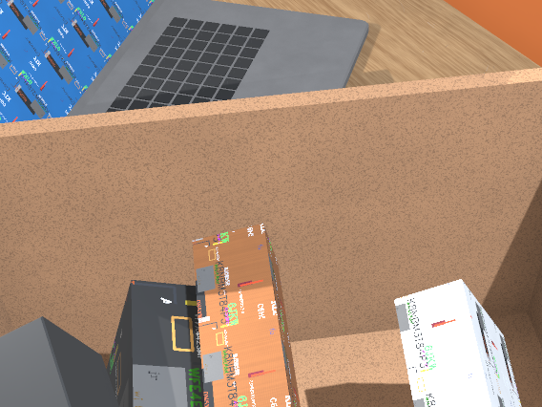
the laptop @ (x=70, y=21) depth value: 85.3 cm
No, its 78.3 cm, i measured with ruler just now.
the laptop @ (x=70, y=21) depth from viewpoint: 78.3 cm
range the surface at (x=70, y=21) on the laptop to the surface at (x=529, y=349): 48.9 cm
